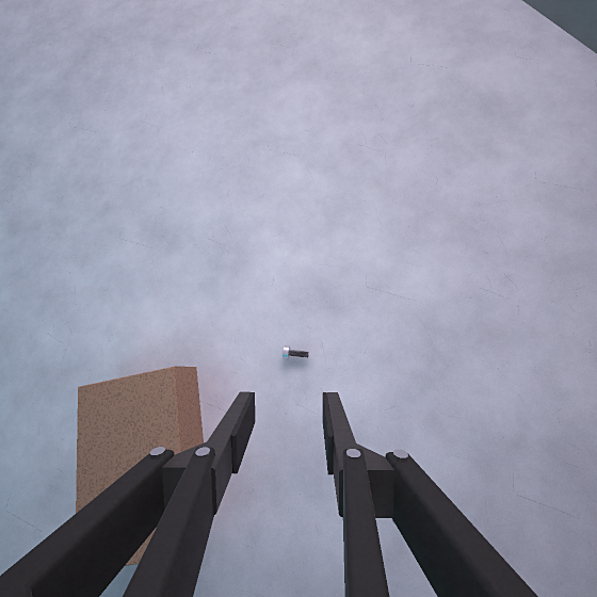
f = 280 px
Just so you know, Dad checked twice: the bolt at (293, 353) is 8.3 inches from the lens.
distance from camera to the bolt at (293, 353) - 8.3 inches.
